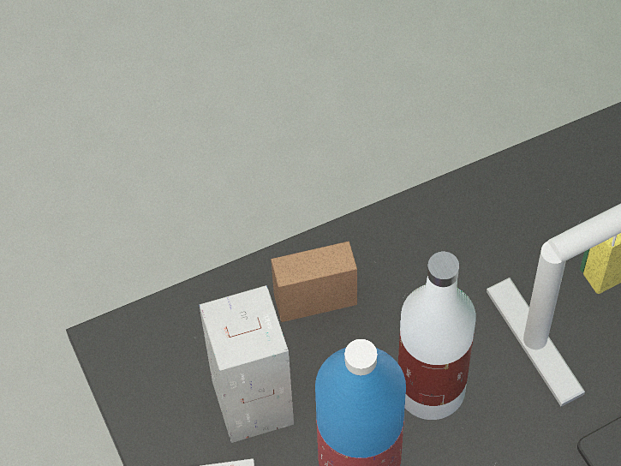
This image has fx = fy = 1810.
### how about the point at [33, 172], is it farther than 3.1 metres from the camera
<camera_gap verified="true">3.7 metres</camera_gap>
yes

